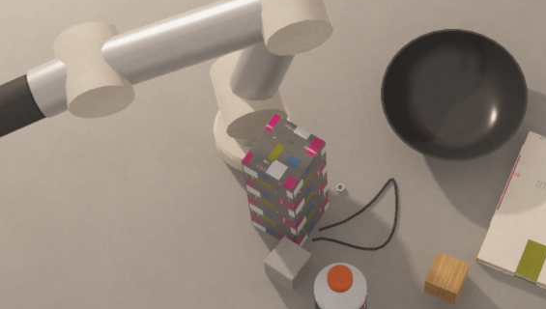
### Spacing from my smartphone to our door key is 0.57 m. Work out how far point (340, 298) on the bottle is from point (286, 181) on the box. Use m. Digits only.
0.16

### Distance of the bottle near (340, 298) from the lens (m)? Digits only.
1.95

